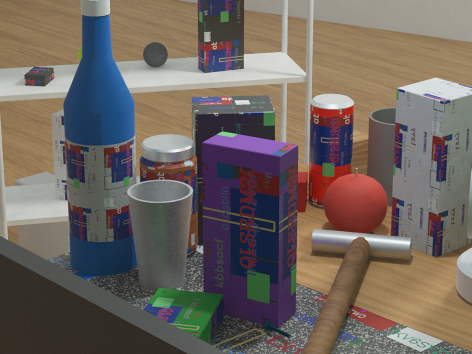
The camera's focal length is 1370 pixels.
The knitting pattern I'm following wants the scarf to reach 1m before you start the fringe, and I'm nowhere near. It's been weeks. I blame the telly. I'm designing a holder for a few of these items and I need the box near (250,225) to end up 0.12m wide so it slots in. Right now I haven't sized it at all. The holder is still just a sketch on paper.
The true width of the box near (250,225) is 0.09m.
